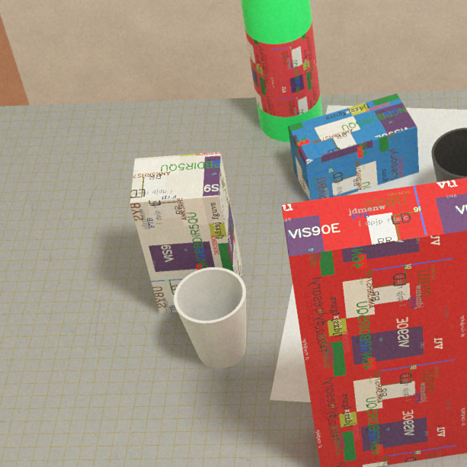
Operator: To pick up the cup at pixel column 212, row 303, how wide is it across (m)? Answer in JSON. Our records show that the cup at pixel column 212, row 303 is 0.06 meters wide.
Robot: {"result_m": 0.06}
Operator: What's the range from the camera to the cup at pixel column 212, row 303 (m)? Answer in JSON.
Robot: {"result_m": 1.26}
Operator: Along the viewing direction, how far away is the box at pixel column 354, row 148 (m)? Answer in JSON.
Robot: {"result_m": 1.36}
